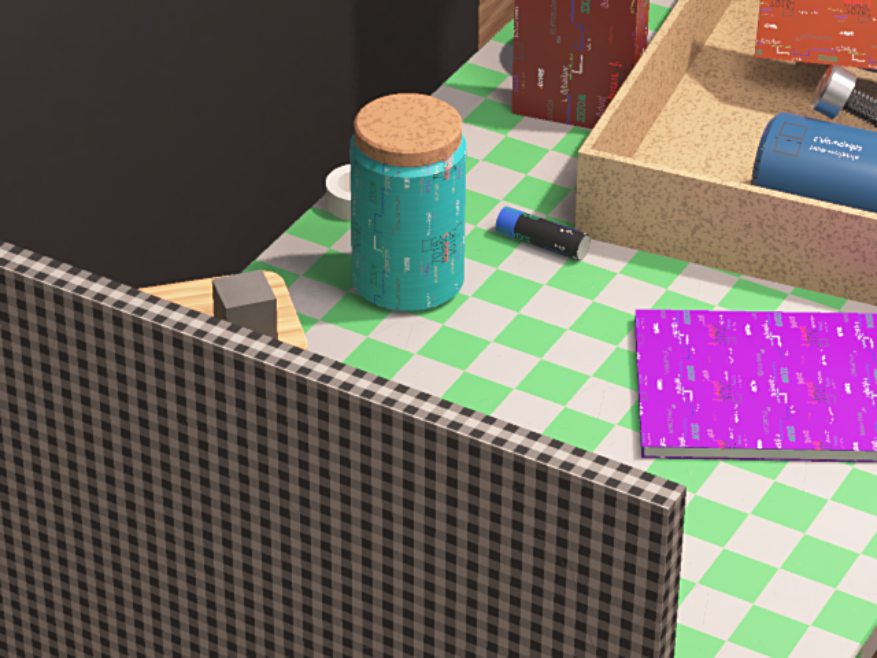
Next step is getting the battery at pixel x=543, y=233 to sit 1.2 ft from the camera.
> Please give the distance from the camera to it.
About 7.4 ft.
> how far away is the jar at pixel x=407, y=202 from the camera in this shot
About 7 ft.
